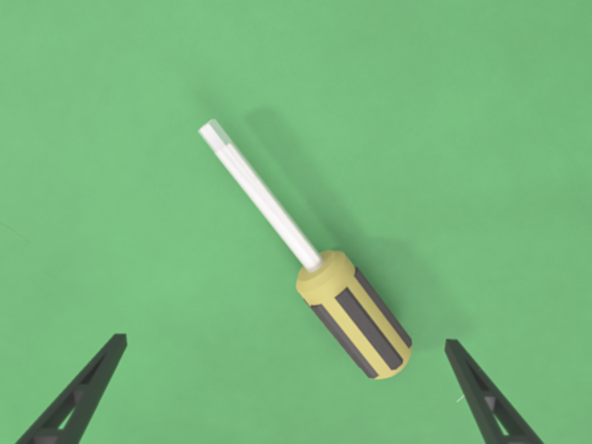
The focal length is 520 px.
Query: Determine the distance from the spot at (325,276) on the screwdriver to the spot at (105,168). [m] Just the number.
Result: 0.097
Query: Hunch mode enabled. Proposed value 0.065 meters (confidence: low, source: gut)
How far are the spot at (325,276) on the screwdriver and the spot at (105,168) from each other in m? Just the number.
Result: 0.097
